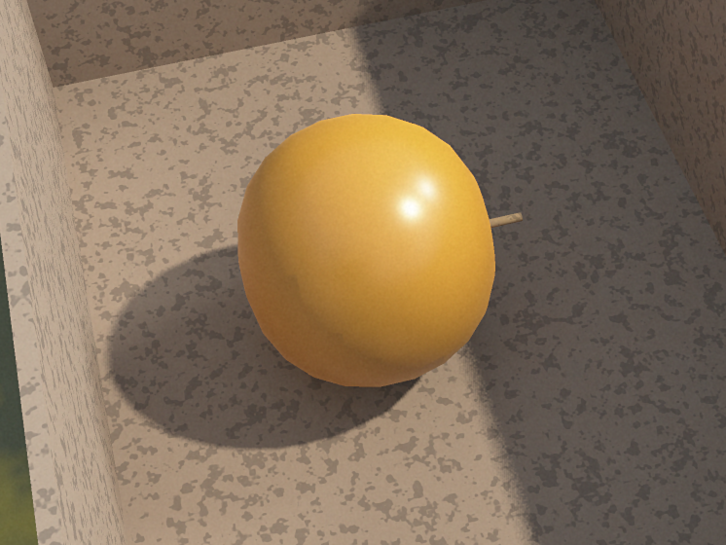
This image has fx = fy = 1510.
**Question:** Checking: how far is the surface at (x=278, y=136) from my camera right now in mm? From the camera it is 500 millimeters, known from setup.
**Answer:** 500 millimeters

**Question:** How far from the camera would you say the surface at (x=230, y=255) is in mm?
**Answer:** 469 millimeters

